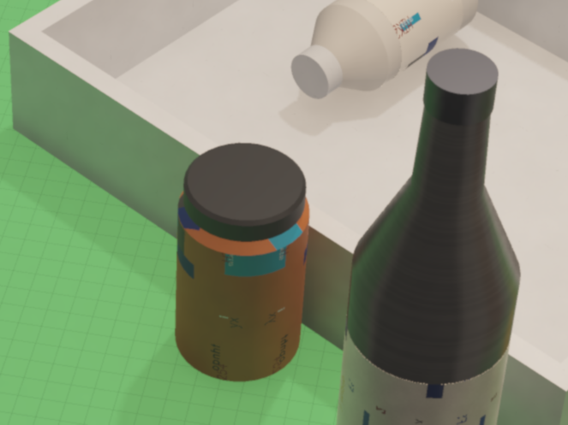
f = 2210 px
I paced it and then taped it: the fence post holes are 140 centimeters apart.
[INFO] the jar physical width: 7 centimeters
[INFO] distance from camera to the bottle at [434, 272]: 95 centimeters
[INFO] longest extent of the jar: 13 centimeters
